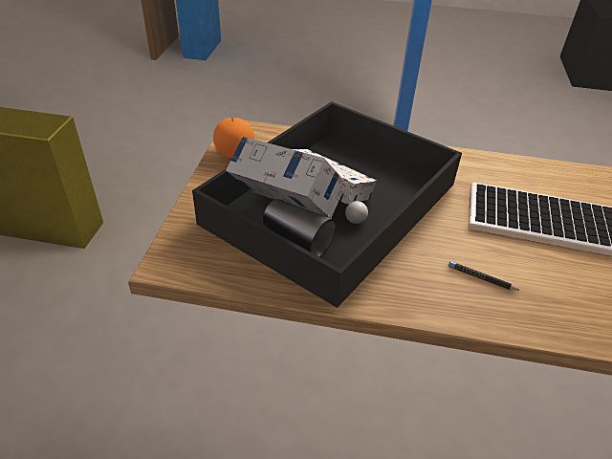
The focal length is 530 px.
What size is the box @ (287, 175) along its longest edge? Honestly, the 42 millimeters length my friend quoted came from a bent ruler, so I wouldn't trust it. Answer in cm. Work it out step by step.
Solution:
Distance from the camera ≈ 86.7 cm
Opposite edges: (232, 156), (341, 192)
Apparent size = √((341 − 232)² + (192 − 156)²) = 115 px
Physical size = distance from the camera × apparent size / focal length = 86.7 × 115 / 530 = 18.8 cm
